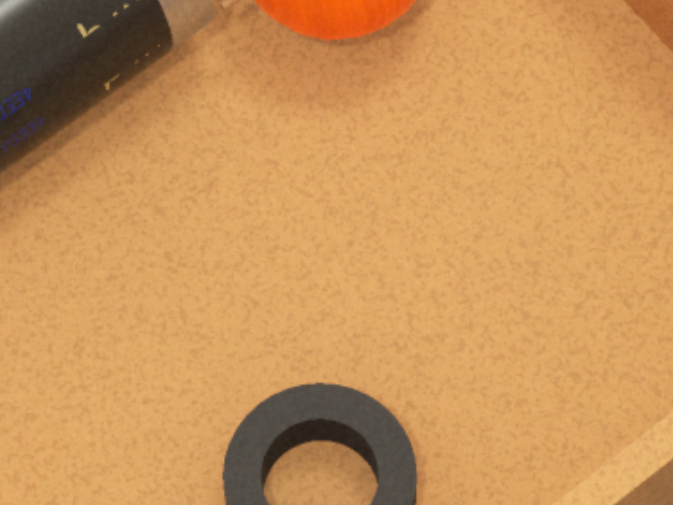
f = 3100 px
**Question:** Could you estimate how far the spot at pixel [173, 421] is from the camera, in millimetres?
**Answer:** The camera sees the spot at pixel [173, 421] at a depth of 867 mm.

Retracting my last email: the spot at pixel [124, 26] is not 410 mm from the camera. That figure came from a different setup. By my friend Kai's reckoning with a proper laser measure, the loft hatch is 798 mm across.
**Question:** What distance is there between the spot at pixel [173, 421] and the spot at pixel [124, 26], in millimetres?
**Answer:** As the crow flies, the spot at pixel [173, 421] to the spot at pixel [124, 26] is 111 mm.

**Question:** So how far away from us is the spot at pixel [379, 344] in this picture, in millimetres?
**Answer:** The depth of the spot at pixel [379, 344] is 875 mm.

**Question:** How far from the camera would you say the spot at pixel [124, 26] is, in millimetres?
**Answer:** The distance from the camera to the spot at pixel [124, 26] is 858 mm.

